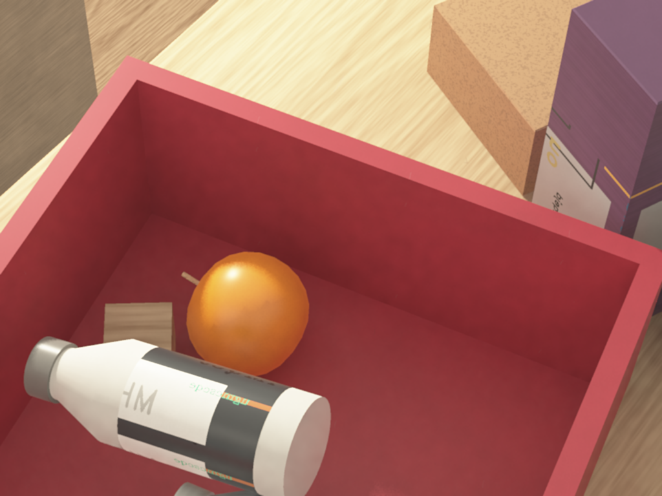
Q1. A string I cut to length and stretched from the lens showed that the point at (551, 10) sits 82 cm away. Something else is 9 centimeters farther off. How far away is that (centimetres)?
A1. 91 centimeters.

